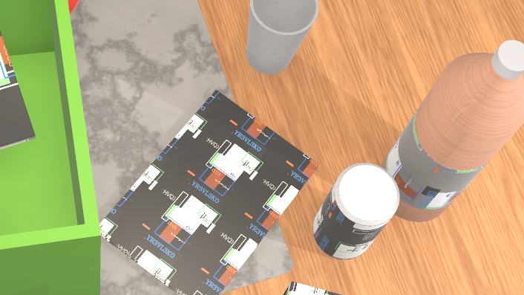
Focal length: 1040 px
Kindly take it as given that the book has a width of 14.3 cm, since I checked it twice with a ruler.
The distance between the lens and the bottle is 94.8 cm.
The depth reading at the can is 101.7 cm.
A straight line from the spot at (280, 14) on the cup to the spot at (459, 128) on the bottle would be 31.1 cm long.
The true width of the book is 14.3 cm.
